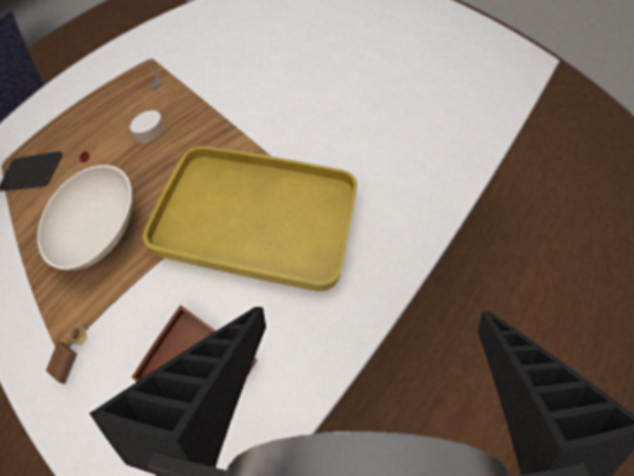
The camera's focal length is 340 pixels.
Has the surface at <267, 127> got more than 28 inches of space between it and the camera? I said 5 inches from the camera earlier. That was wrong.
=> No
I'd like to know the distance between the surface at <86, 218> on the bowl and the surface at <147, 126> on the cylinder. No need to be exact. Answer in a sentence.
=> Measured in 3D, the distance from the surface at <86, 218> on the bowl to the surface at <147, 126> on the cylinder is 6 inches.
